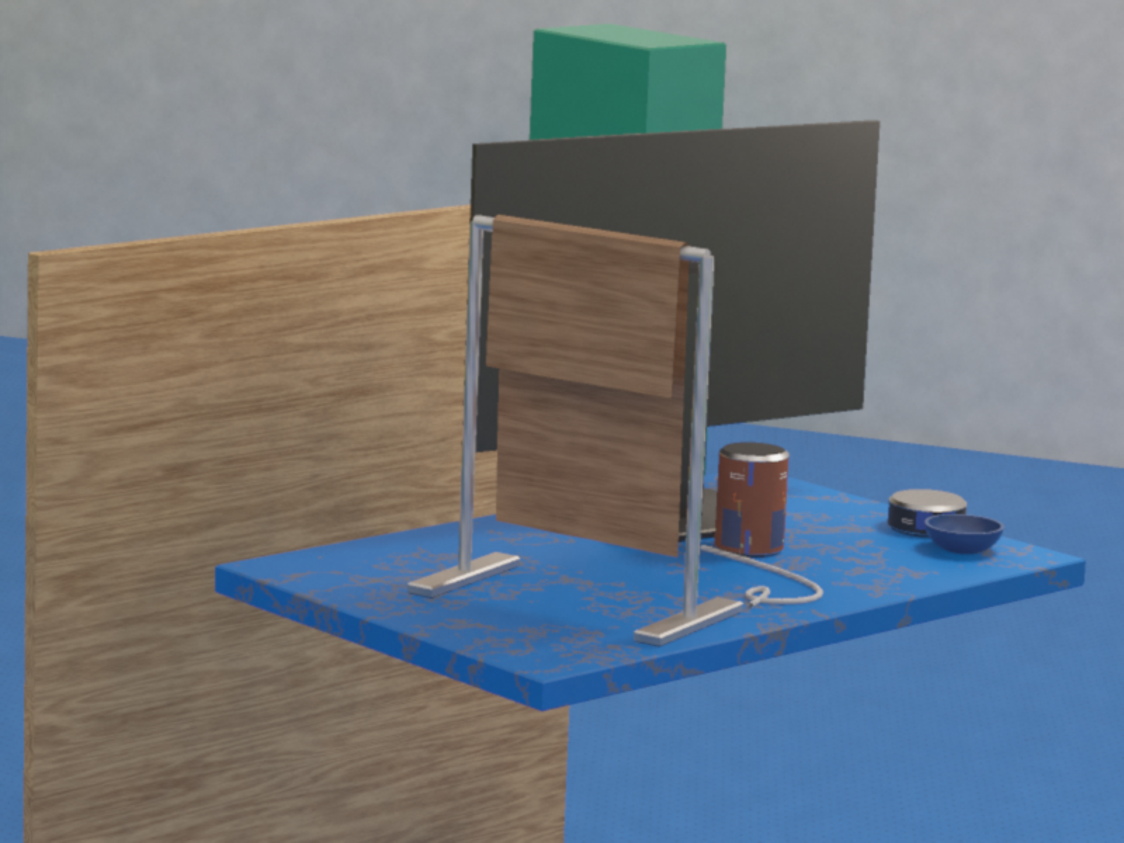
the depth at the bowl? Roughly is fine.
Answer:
Around 396 cm.
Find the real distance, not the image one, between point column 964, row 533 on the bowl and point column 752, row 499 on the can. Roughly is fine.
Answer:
Around 23 cm.
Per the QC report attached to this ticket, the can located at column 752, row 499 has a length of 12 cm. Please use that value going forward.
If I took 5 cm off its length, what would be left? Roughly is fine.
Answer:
7 cm.
